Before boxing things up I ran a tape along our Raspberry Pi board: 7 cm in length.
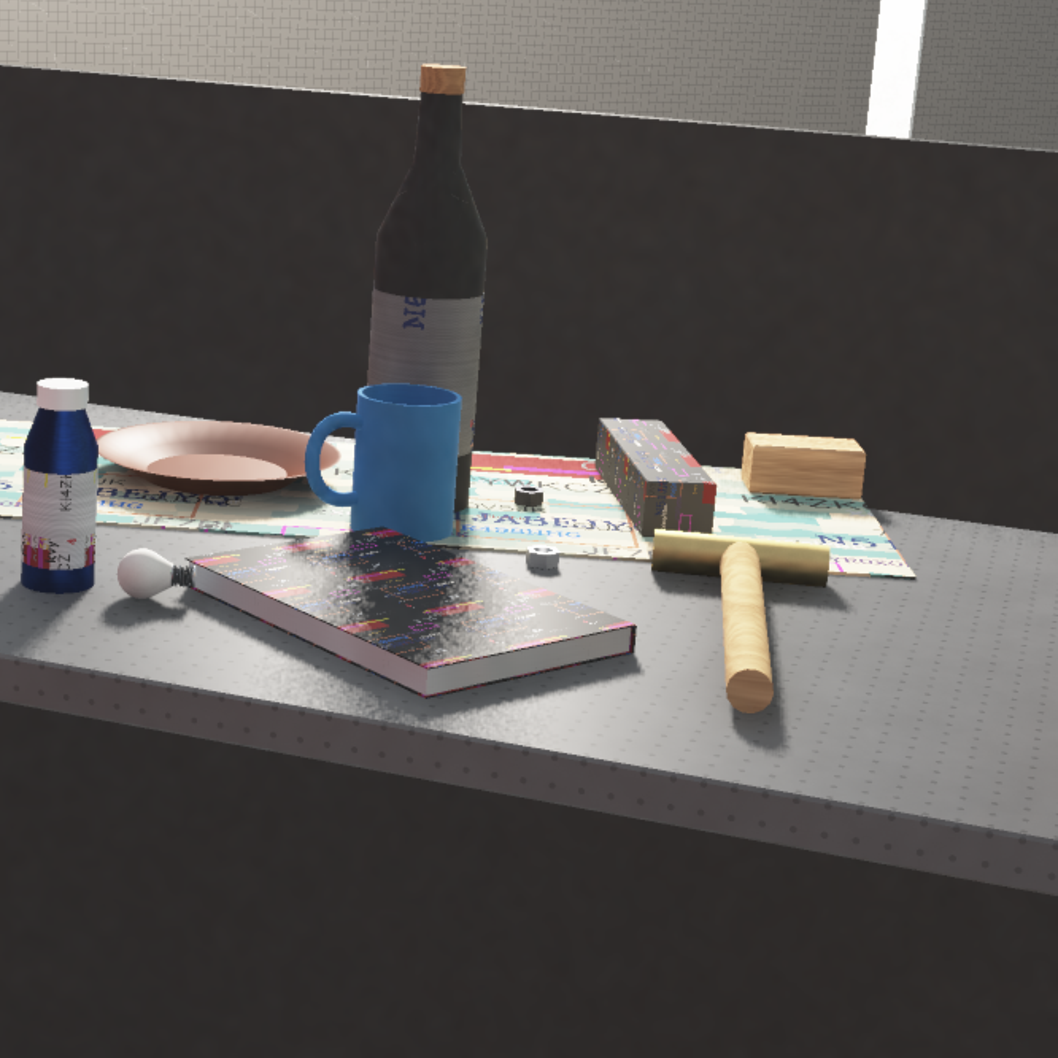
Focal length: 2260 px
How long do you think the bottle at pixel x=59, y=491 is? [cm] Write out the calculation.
Distance ≈ 133.0 cm
Edges: (57, 593), (62, 379)
Size in pixels = √((62 − 57)² + (593 − 379)²) = 214 px
Actual size = distance × size in pixels / focal length = 133.0 × 214 / 2260 = 12.6 cm
